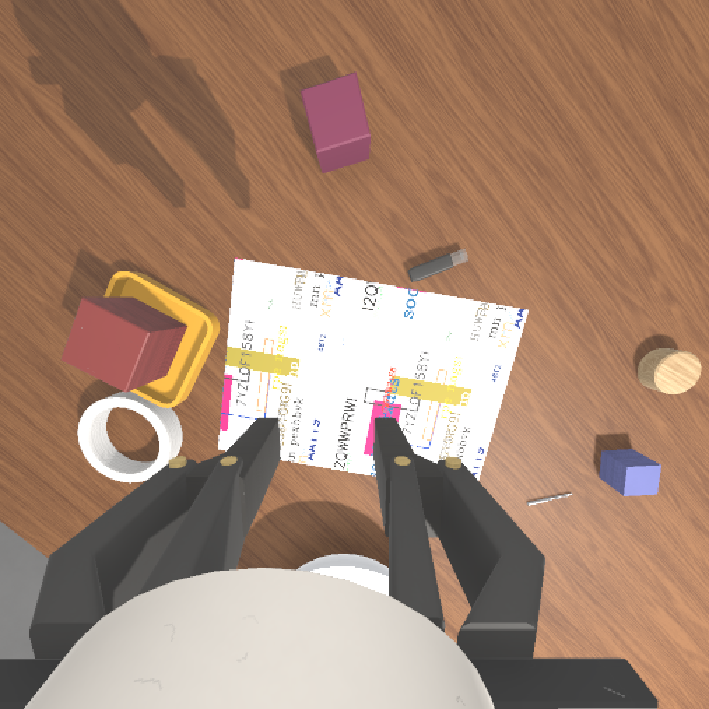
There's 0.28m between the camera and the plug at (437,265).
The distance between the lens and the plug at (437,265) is 0.28m.
